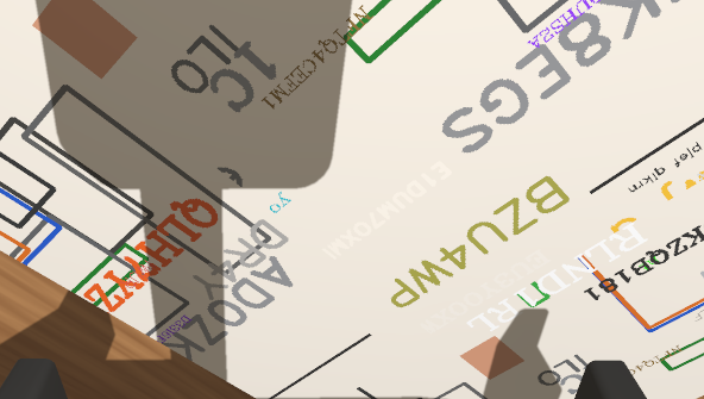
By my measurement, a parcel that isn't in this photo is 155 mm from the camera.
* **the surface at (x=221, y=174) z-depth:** 118 mm
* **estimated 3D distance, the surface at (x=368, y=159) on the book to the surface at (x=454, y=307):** 46 mm
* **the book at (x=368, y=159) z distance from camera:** 118 mm
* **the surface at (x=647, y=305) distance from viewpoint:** 146 mm
